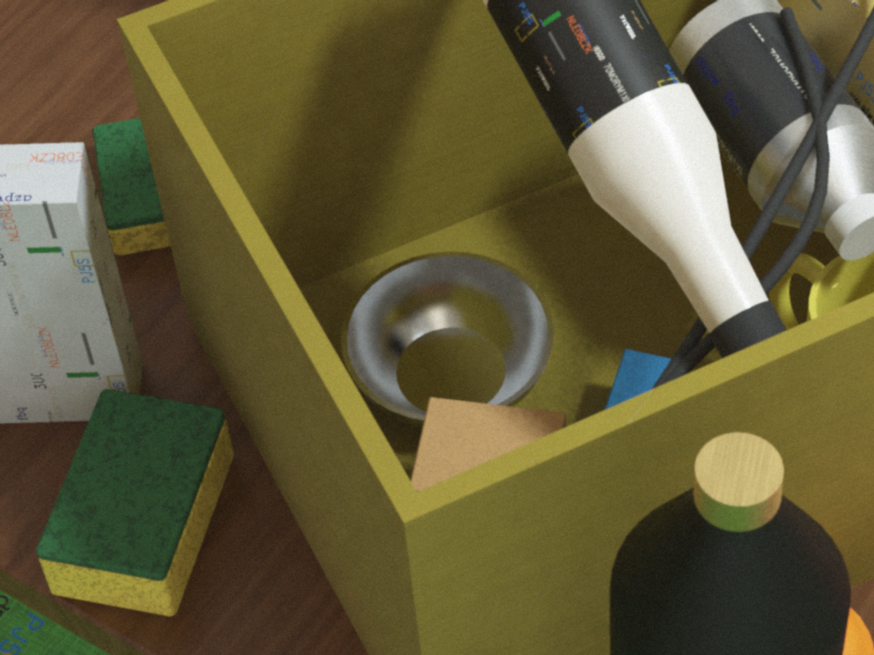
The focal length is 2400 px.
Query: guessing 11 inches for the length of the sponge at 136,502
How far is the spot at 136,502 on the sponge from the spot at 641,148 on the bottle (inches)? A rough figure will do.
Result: ~12 inches.
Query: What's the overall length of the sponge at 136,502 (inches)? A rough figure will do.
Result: ~4 inches.
